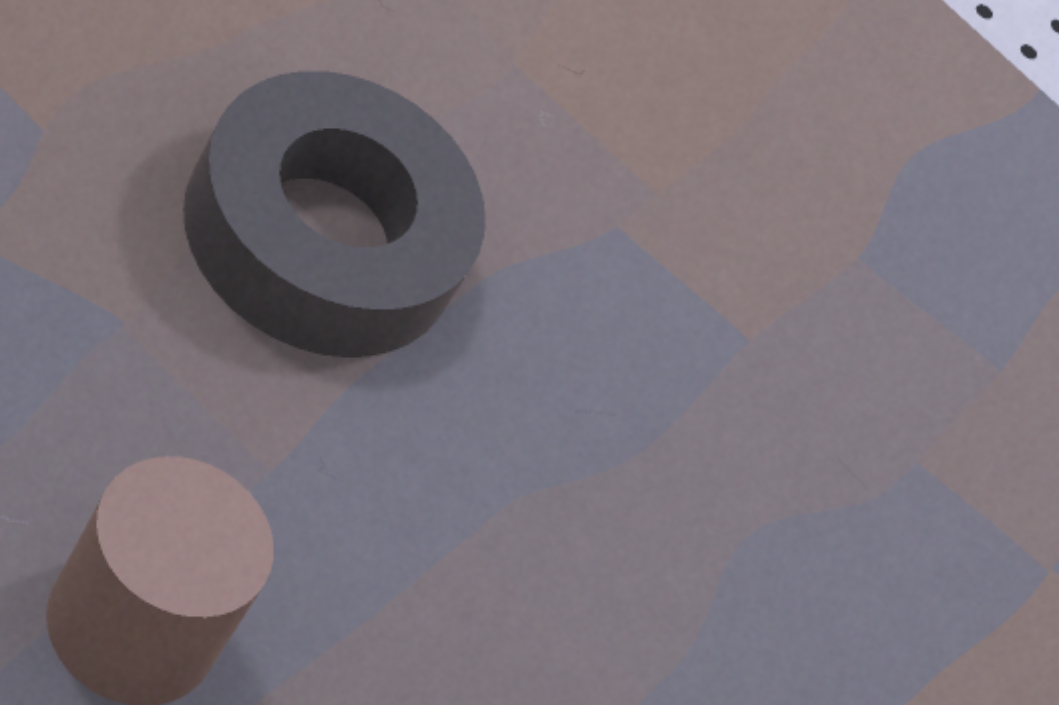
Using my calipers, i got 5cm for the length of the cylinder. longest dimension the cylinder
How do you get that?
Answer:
True size ≈ 5.0 cm (as stated)
So the length is 5.0 cm.
